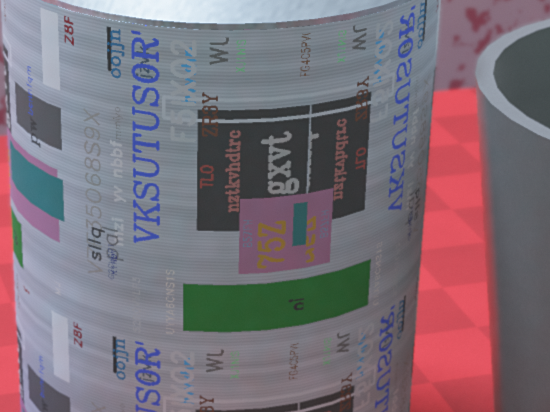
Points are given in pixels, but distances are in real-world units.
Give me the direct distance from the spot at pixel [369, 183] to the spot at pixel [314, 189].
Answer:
Around 0.011 metres.
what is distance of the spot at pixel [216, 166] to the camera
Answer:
Around 0.266 metres.
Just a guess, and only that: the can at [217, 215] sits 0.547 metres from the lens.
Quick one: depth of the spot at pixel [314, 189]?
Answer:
Around 0.271 metres.
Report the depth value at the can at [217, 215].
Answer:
Around 0.269 metres.
